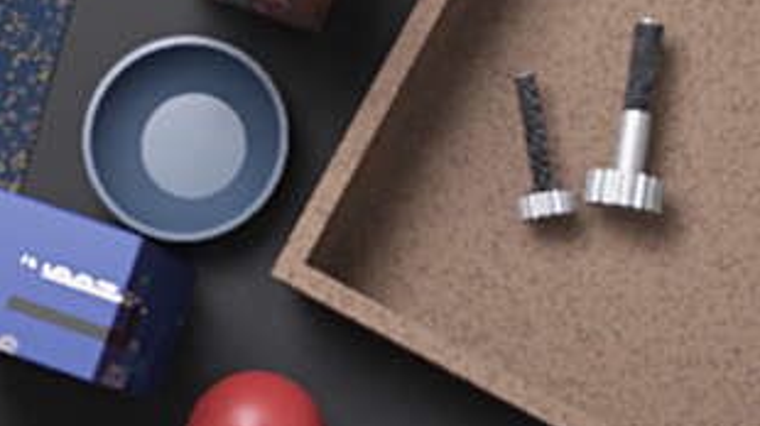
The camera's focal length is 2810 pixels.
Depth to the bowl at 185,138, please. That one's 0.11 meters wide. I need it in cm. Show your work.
Real size = 11.0 cm (given)
Edges: (84, 138), (285, 138)
Size in the image = 285 - 84 = 201 px
Distance from the camera = focal length * real size / size in the image = 2810 * 11.0 / 201 = 153.8 cm
